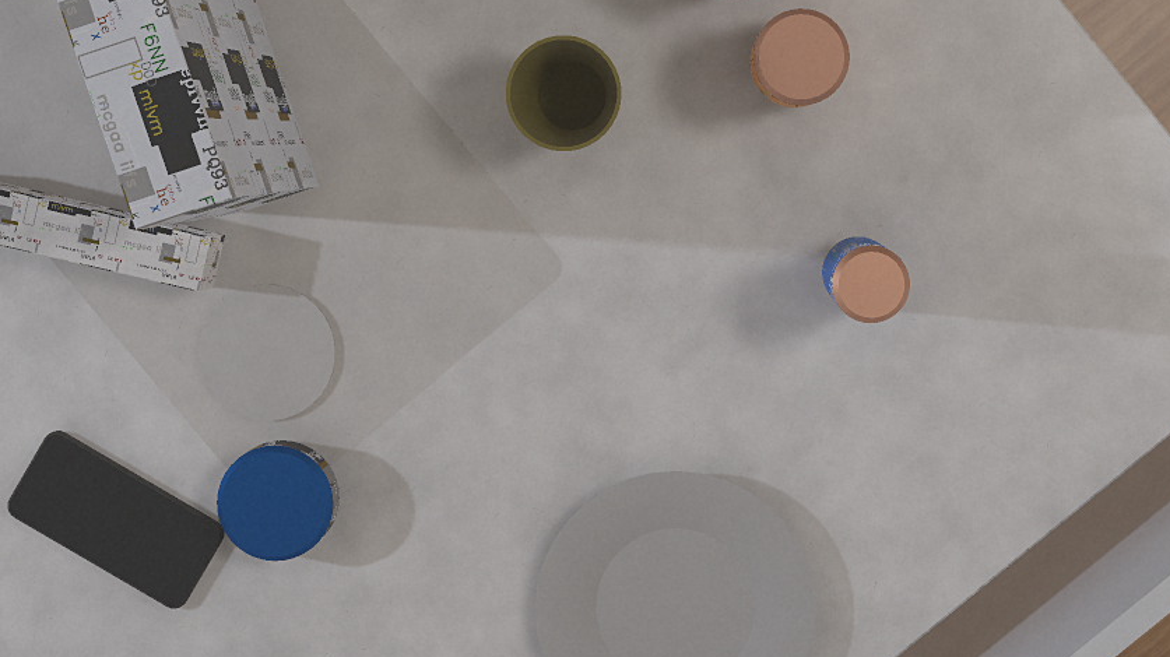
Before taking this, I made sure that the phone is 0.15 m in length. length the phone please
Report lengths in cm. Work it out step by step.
Real size = 15.0 cm (your figure)
So the length is 15.0 cm.
